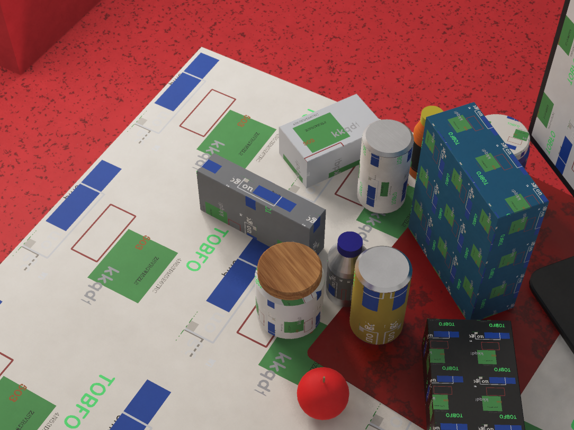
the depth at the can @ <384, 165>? 1258 millimetres
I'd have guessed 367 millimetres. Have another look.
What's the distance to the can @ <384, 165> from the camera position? 1258 millimetres
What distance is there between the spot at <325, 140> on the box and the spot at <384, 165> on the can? 120 millimetres
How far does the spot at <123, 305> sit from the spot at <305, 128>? 348 millimetres
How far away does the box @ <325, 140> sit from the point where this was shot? 1347 millimetres
